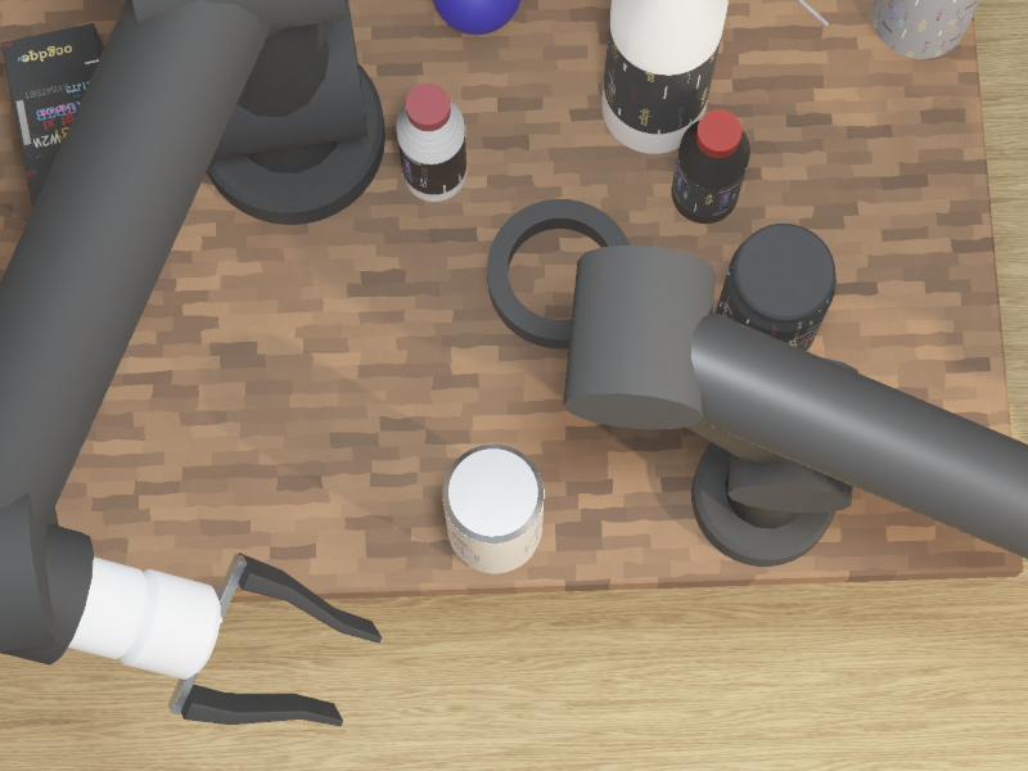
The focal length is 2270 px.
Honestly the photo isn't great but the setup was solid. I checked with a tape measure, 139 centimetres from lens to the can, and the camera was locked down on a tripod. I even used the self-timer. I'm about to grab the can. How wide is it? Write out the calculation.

Depth ~ 139.0 cm (from the question)
Opposite edges: (445, 508), (542, 508)
Span in the image = 542 - 445 = 97 px
Physical span = depth * span in the image / focal length = 139.0 * 97 / 2270 = 5.9 cm
